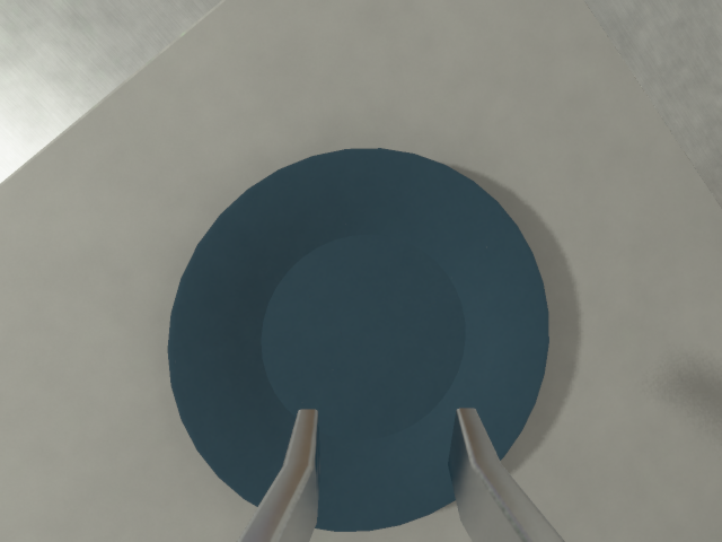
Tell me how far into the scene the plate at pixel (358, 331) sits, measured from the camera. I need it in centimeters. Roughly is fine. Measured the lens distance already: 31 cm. 31 cm.
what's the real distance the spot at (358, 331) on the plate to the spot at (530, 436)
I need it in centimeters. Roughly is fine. Approx. 16 cm.
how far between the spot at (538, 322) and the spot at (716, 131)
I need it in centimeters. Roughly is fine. Approx. 151 cm.
